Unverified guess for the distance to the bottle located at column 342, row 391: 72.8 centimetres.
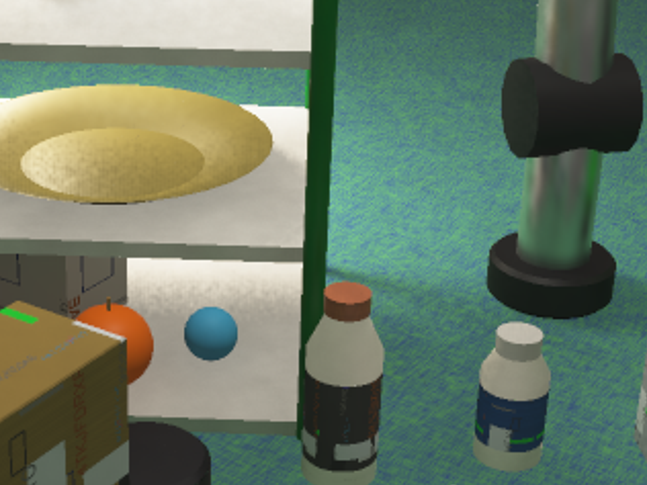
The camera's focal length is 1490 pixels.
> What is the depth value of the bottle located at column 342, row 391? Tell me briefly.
Roughly 94 centimetres from the viewpoint.
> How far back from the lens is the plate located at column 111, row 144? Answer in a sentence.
It's roughly 110.8 centimetres from the lens.
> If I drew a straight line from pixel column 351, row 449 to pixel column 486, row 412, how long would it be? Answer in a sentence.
They're about 9.9 centimetres apart.
